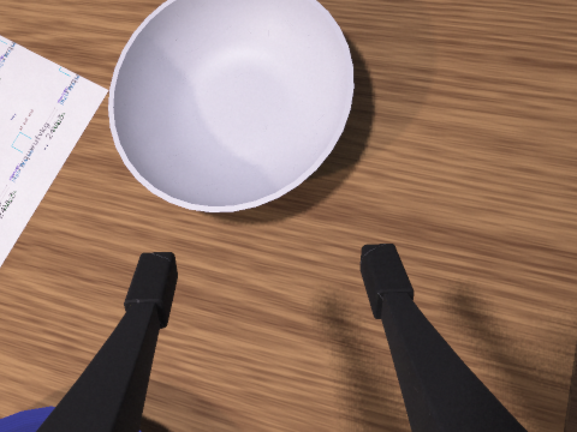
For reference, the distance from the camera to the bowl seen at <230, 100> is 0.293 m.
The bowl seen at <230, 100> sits 0.293 m from the camera.
